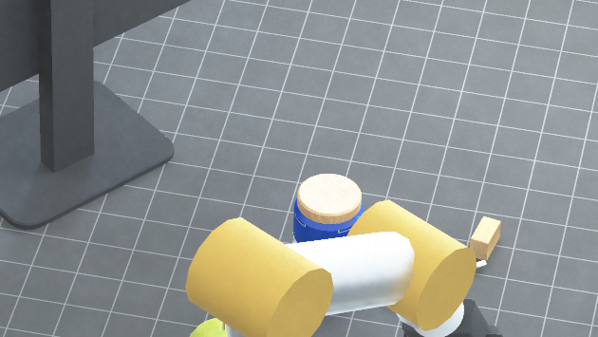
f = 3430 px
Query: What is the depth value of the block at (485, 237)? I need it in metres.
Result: Depth: 3.69 m.
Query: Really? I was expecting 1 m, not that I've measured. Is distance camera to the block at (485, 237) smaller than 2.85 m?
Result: no
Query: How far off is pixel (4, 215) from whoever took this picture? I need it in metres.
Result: Estimated at 3.72 m.
